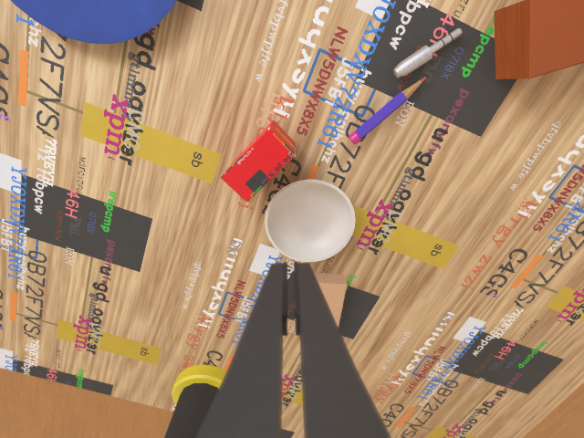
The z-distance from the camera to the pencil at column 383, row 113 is 0.296 m.
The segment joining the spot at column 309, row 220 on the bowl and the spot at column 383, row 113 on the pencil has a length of 0.133 m.
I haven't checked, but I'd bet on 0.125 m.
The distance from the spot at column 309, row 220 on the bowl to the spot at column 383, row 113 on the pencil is 0.133 m.
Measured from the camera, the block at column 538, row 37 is 0.238 m away.
